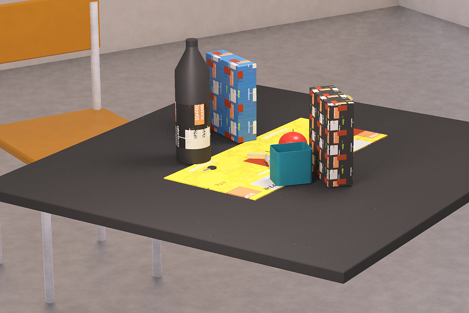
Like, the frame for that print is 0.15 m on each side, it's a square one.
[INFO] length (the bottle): 0.32 m
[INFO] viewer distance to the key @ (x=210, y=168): 4.24 m
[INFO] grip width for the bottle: 0.09 m
